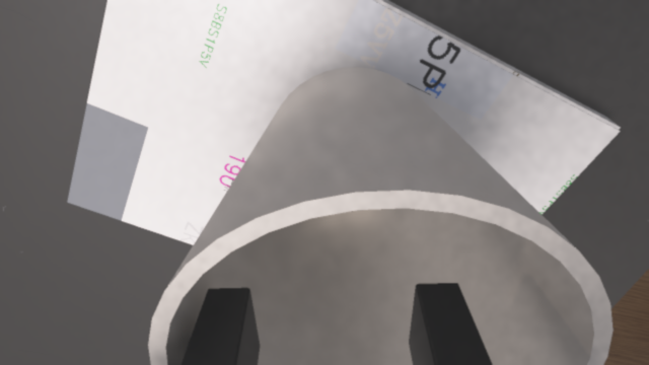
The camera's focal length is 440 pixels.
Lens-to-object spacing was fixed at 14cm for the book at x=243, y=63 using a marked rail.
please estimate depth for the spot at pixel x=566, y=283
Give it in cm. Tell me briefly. The camera is 7.8cm from the spot at pixel x=566, y=283.
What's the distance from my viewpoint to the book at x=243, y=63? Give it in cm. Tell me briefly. That's 14cm.
